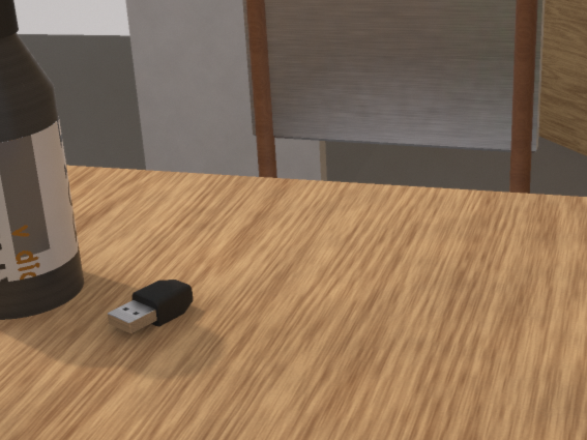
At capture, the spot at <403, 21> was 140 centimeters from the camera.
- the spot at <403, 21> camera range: 140 centimeters
